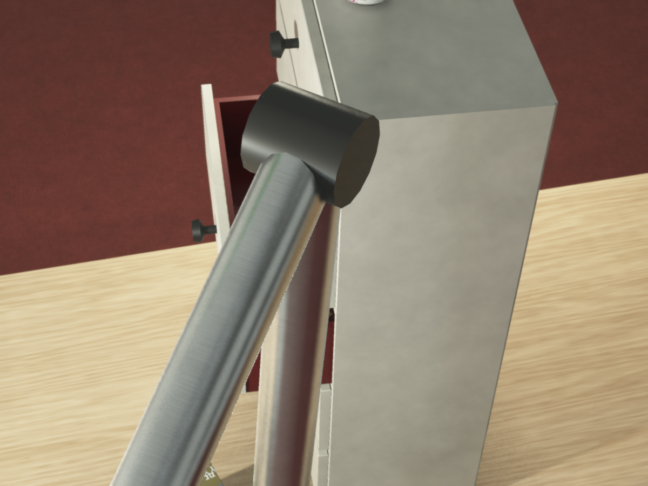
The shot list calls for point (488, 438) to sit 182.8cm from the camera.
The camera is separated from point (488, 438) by 152.8cm.
